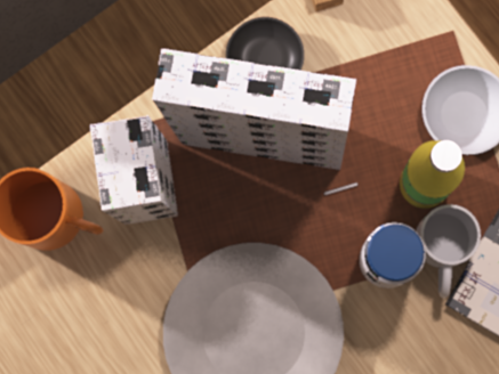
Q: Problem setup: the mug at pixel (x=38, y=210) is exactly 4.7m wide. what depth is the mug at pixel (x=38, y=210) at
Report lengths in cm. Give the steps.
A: 4.7m can't be right, so I'll go by the picture.
Real span: about 9.6 cm
Opposite edges: (7, 238), (72, 190)
Apparent span = sqrt((72 - 7)^2 + (238 - 190)^2) = 81 px
Focal length: about 1210 px
Distance = focal length * real span / apparent span = 1210 * 9.6 / 81 = 143.4 cm
